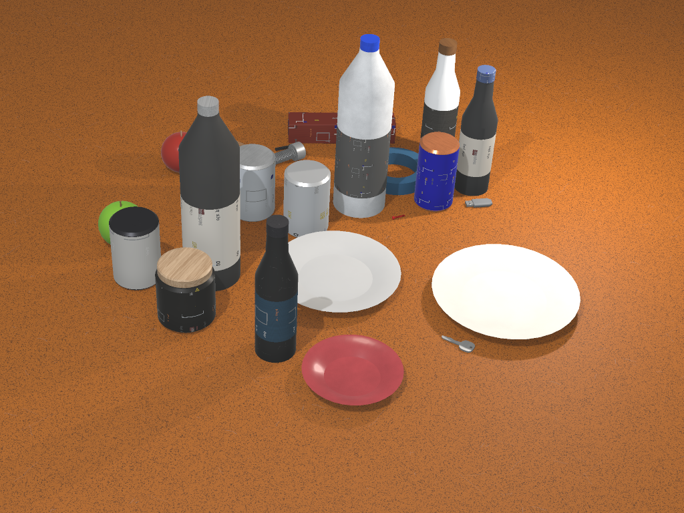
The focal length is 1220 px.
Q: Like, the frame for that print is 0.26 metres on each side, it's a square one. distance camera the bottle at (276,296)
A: ~1.68 metres
